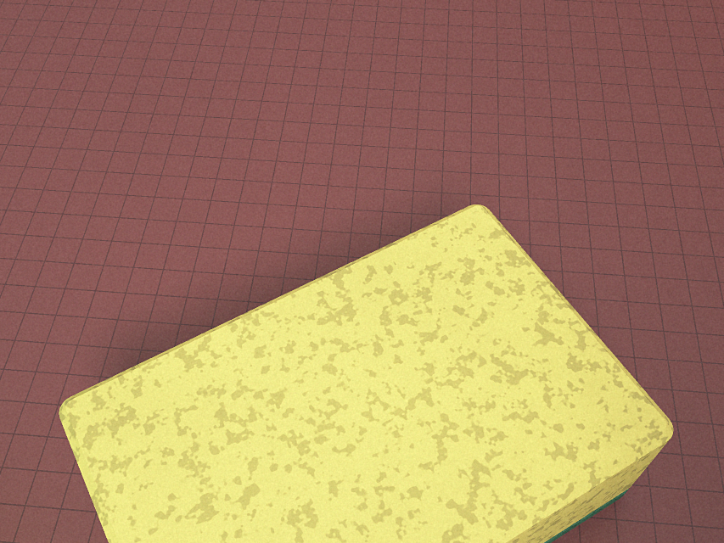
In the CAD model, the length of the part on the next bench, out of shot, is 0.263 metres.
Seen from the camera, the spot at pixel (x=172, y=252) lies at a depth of 0.239 metres.
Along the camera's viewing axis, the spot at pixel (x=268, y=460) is 0.161 metres out.
